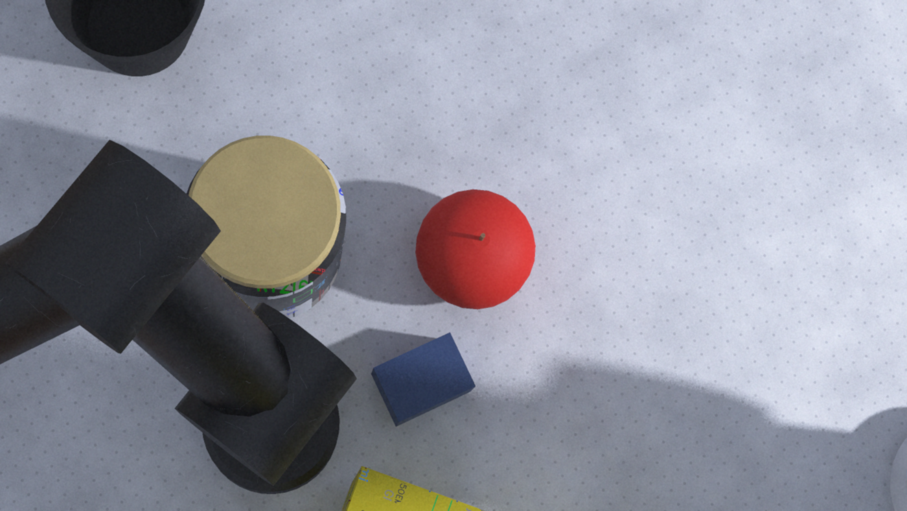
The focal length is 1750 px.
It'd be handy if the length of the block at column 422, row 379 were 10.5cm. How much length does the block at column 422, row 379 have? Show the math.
Depth ≈ 99.7 cm
Opposite edges: (382, 398), (462, 360)
Apparent span = √((462 − 382)² + (398 − 360)²) = 89 px
Real span = depth × apparent span ÷ focal length = 99.7 × 89 ÷ 1750 = 5.1 cm
